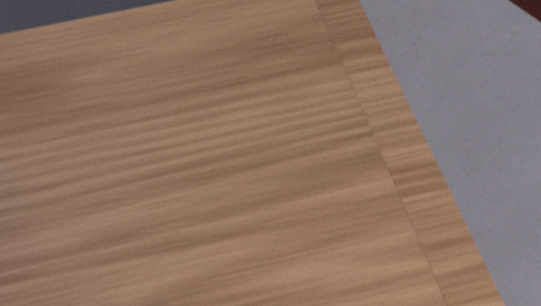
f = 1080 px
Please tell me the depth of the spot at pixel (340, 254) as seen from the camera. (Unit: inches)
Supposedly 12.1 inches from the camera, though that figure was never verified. 13.2
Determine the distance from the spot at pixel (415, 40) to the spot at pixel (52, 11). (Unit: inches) 16.2
